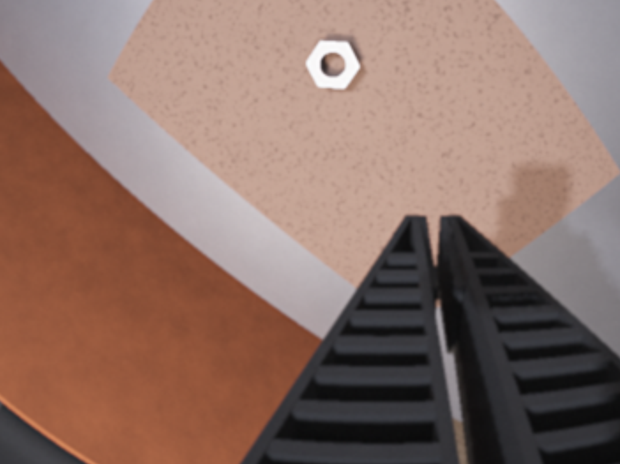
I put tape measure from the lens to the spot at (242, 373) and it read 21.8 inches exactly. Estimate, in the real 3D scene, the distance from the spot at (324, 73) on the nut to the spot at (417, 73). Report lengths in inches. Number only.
2.6
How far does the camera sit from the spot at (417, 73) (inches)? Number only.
10.3
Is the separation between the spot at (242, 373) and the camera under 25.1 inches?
Yes
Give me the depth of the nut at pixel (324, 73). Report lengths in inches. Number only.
10.4
